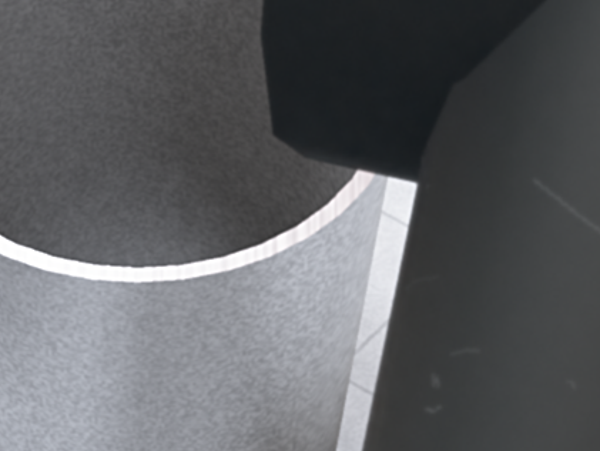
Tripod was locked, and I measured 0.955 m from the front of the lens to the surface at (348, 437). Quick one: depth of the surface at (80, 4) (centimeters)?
About 91.2 centimetres
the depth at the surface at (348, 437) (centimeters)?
95.5 centimetres
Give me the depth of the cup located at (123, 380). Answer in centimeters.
About 87.8 centimetres
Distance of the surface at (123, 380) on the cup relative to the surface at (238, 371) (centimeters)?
About 1.5 centimetres
